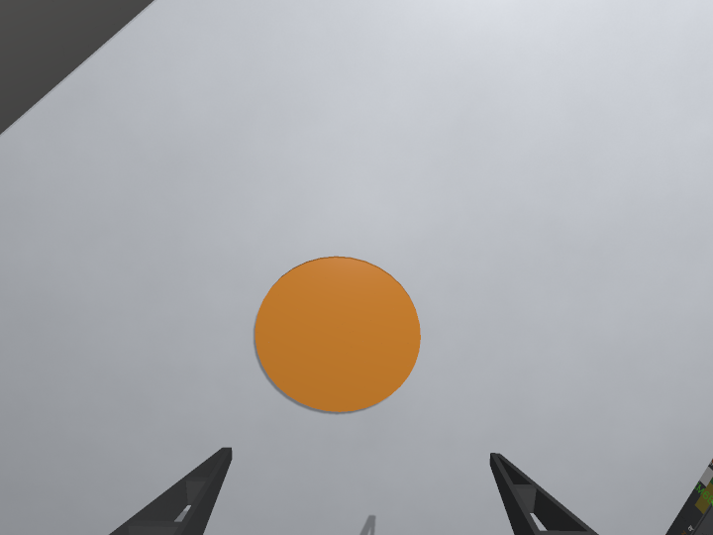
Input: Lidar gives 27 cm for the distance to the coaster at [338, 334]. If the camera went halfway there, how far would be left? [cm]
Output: 13.5 cm
